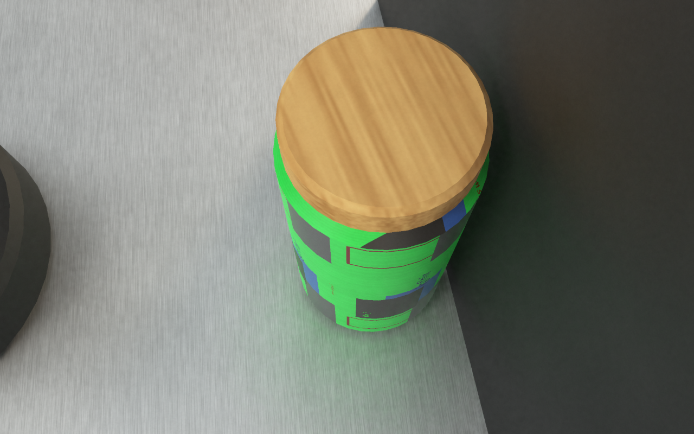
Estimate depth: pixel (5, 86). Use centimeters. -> 33.7 cm
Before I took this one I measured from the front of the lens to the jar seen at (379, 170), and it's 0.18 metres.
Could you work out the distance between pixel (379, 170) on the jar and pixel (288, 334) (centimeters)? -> 15.1 cm
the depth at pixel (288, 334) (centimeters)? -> 31 cm
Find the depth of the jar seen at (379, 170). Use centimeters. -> 18 cm
